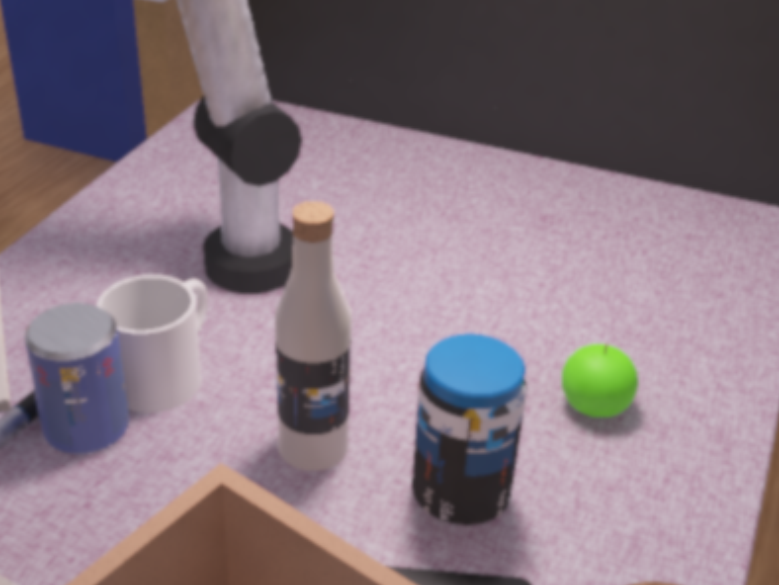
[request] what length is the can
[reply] It comes to about 12.5 cm.
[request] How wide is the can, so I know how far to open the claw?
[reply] Close to 7 cm.
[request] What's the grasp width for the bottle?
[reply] Somewhere near 5.7 cm.
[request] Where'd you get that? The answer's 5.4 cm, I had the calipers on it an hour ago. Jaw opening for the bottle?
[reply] 5.4 cm wide.
